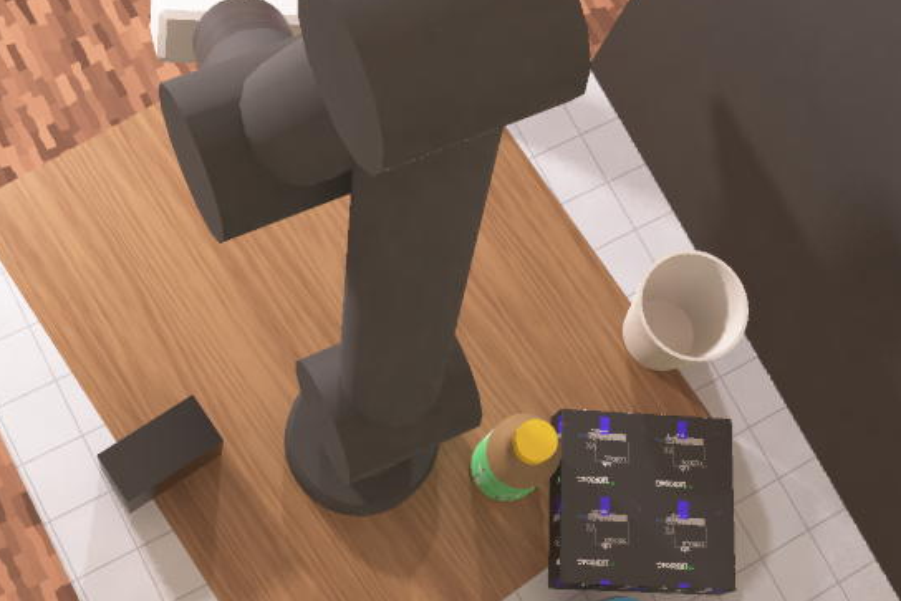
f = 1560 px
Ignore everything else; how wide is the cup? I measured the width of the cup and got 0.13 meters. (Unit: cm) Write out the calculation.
Actual size ~ 13.0 cm (as stated)
Answer: 13.0 cm
